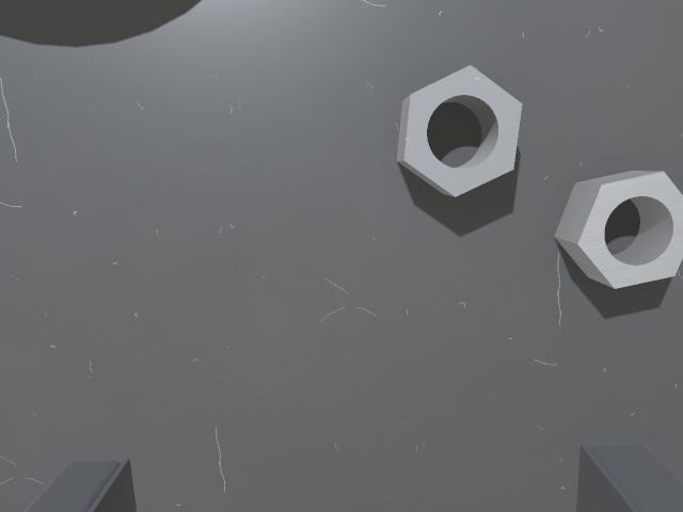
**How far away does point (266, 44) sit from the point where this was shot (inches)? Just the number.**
7.6

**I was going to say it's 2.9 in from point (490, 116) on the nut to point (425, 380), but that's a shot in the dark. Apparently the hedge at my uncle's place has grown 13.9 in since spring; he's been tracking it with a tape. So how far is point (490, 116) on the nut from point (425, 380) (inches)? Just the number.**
4.2

